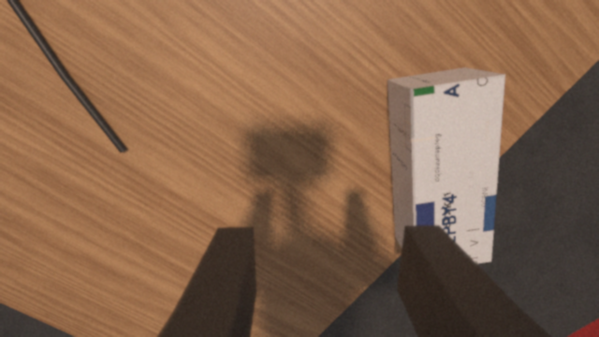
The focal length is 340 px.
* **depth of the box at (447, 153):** 0.149 m
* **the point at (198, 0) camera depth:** 0.154 m
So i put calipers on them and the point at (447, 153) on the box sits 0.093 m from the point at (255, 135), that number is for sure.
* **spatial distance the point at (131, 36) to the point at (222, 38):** 0.042 m
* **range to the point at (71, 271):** 0.203 m
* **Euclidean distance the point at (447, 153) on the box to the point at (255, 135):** 0.093 m
